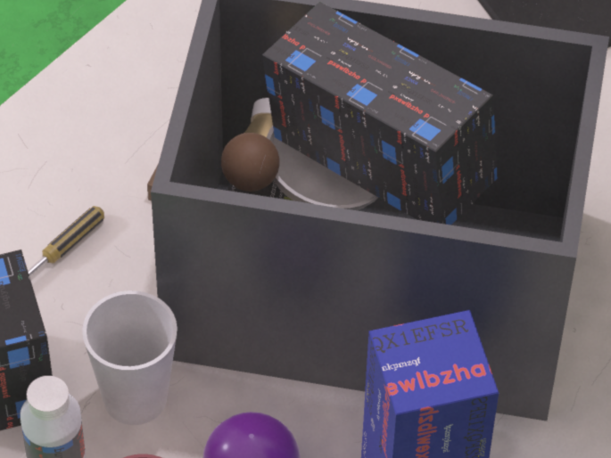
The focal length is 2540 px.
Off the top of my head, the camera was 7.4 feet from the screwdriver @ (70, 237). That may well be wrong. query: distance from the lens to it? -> Approx. 6.6 feet
